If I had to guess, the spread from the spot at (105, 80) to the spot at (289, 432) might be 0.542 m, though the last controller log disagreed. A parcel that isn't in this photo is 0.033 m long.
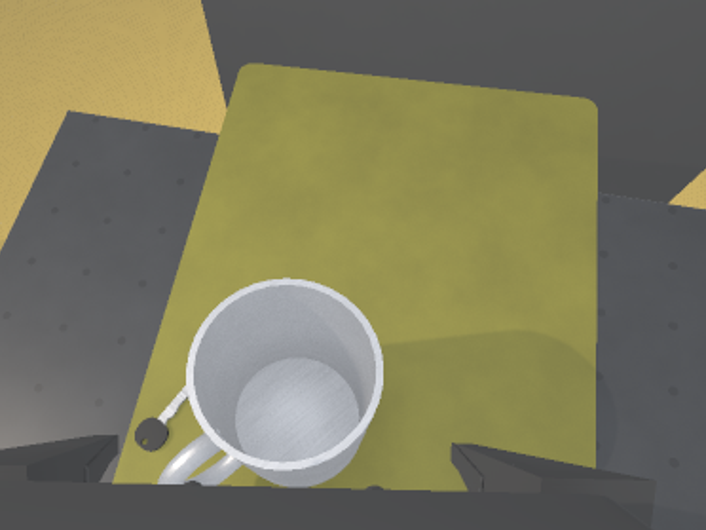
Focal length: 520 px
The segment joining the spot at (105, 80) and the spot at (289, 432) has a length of 1.527 m.
